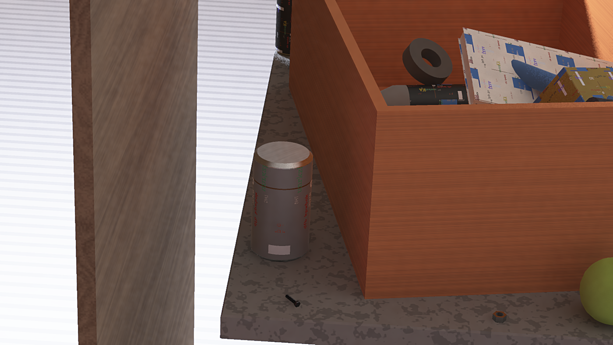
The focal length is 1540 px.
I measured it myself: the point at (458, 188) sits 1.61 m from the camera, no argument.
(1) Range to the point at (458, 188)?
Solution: 1.61 m
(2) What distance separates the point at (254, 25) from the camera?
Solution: Roughly 4.59 m
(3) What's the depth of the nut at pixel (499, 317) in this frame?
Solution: Roughly 1.62 m
